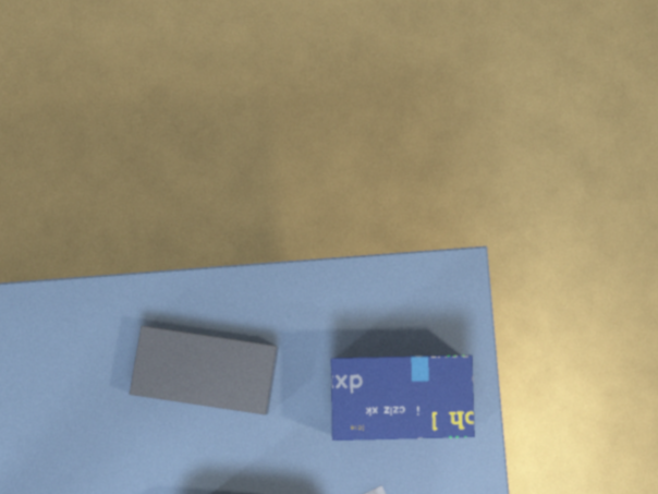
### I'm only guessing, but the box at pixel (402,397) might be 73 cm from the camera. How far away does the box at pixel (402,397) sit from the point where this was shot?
90 cm.

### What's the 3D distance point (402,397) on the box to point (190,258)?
93 cm.

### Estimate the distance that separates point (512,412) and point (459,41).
60 cm.

